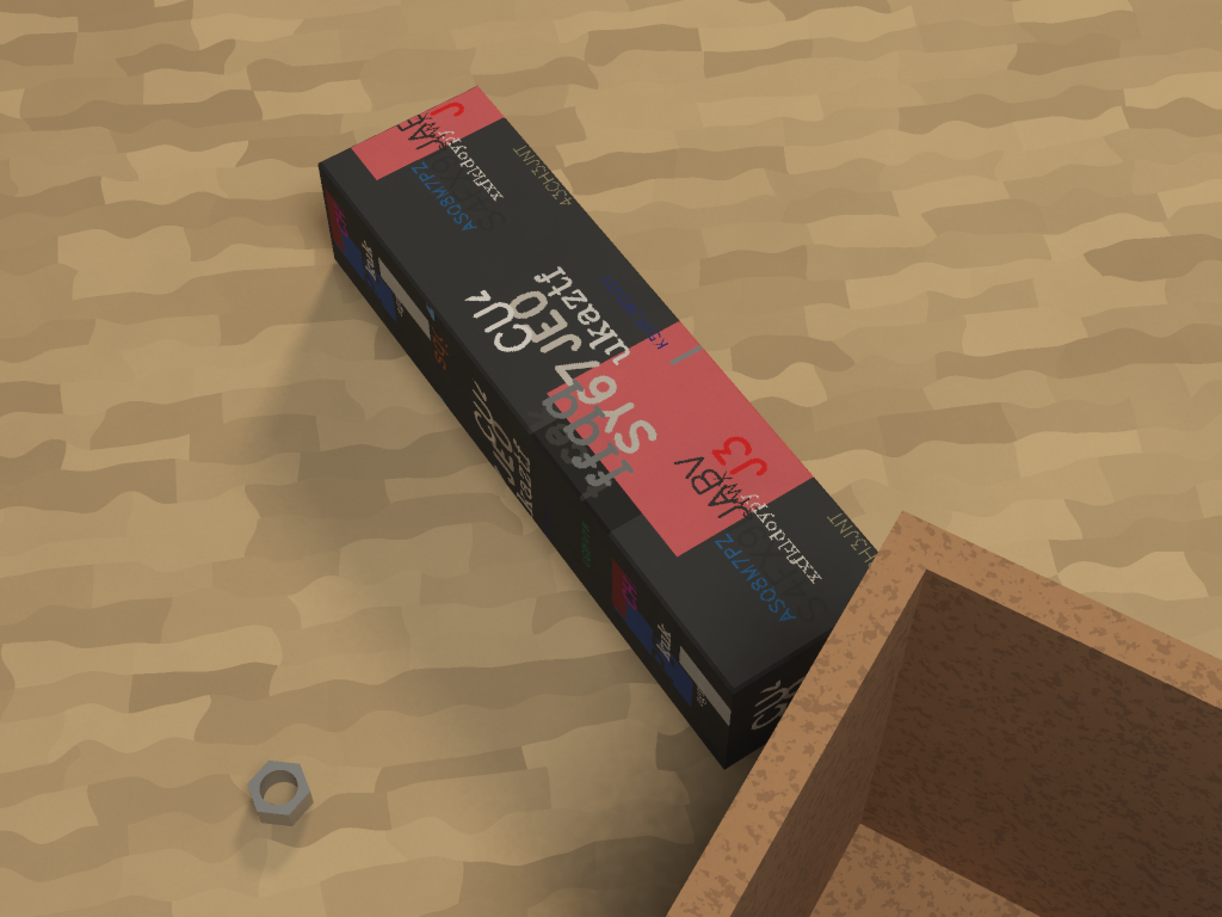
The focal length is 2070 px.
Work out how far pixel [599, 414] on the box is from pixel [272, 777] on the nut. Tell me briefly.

Between pixel [599, 414] on the box and pixel [272, 777] on the nut, the distance is 11.4 cm.

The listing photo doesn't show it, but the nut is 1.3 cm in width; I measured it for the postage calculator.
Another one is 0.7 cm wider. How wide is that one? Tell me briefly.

That comes to 2 cm.

